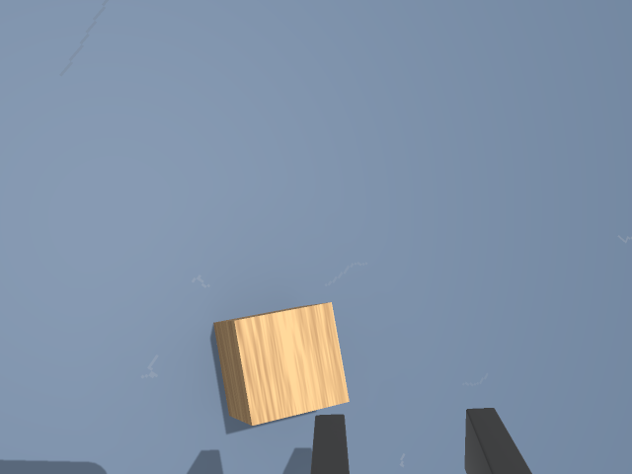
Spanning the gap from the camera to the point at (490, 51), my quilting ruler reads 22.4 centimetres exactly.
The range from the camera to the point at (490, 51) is 22.4 centimetres.
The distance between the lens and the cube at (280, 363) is 16.7 centimetres.
